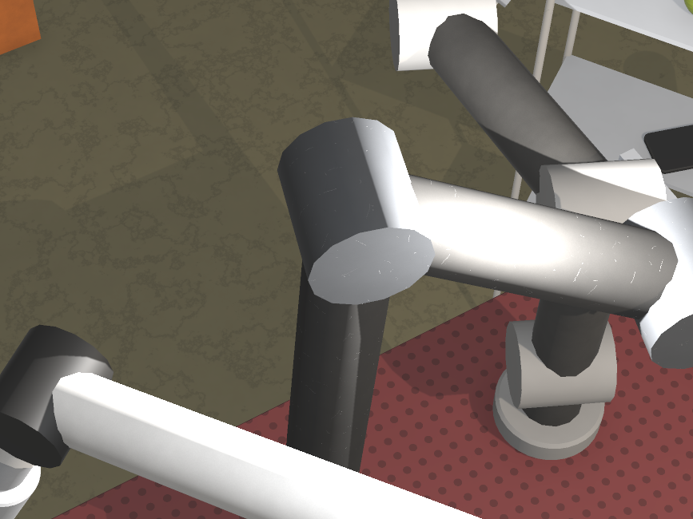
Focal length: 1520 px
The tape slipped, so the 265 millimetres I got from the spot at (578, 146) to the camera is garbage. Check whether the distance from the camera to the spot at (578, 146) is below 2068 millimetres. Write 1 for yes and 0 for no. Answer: 1
